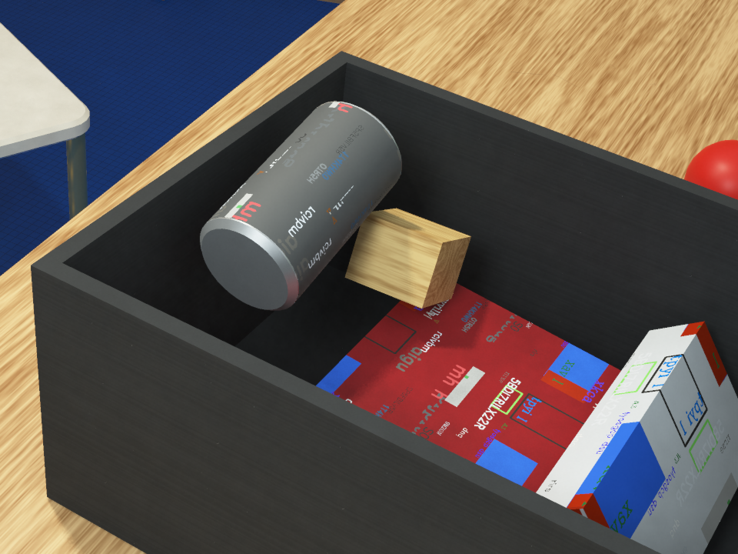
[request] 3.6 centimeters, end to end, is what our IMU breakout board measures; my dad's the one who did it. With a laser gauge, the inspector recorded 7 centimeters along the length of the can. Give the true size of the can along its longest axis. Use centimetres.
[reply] 7 centimeters
